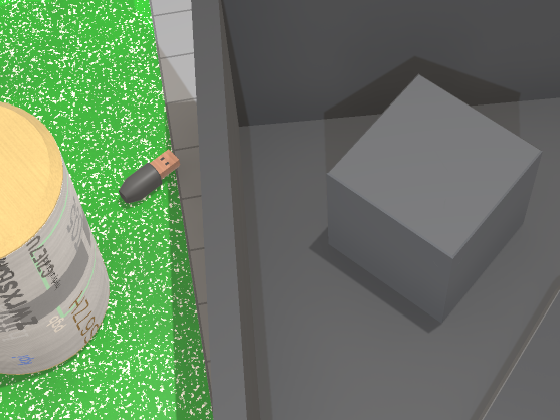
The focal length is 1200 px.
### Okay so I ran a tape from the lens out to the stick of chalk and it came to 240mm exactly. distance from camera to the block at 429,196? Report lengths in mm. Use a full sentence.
The z-distance from the camera to the block at 429,196 is 483mm.

